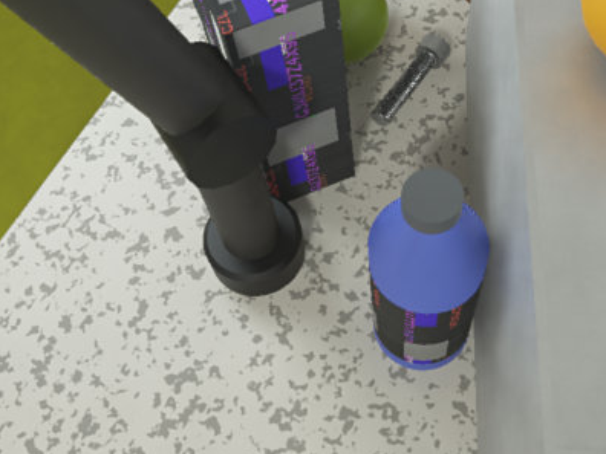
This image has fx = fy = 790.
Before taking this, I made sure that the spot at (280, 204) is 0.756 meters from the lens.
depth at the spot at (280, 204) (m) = 0.756
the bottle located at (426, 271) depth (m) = 0.546
